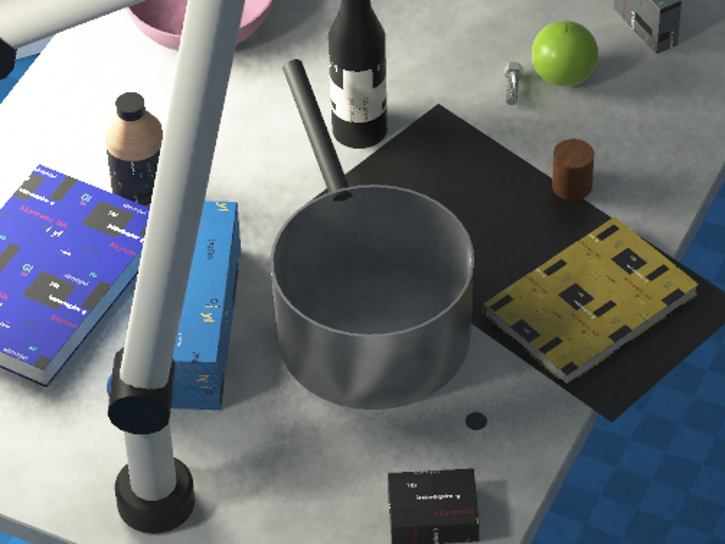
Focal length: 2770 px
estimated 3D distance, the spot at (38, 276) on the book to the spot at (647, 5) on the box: 0.74 metres
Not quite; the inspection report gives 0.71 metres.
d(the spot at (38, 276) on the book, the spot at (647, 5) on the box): 0.71 metres
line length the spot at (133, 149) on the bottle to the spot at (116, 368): 0.37 metres
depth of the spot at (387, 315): 2.71 metres
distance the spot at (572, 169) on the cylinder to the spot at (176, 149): 0.69 metres
